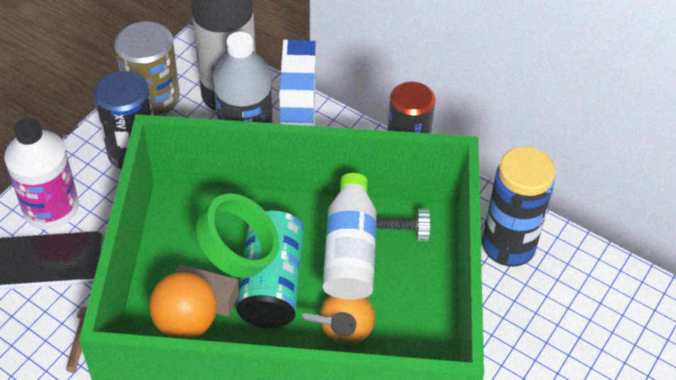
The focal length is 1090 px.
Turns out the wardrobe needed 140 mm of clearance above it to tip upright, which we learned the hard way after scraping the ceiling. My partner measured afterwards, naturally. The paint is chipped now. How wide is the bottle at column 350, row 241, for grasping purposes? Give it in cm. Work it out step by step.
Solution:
Depth ≈ 116.9 cm
Edges: (327, 234), (375, 237)
Apparent span = √((375 - 327)² + (237 - 234)²) = 48 px
Real span = depth · apparent span / focal length = 116.9 · 48 / 1090 = 5.1 cm
